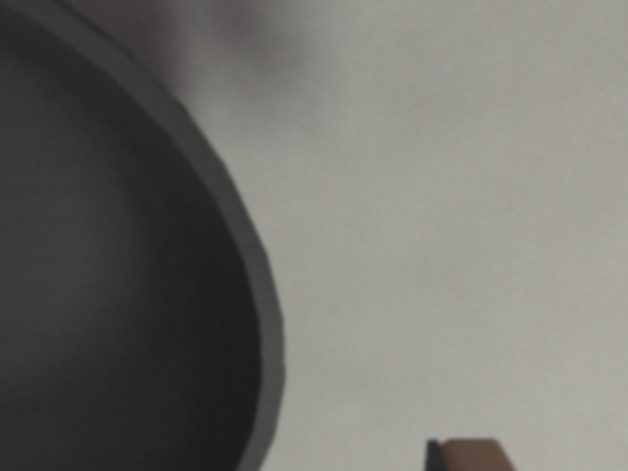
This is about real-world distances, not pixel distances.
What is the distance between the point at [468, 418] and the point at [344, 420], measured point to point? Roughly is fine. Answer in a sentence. The distance from the point at [468, 418] to the point at [344, 420] is 2 centimetres.
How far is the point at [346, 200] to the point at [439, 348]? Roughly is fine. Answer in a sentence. From the point at [346, 200] to the point at [439, 348] it is 3 centimetres.
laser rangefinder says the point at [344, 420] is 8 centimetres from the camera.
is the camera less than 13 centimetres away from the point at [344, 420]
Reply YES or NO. YES.
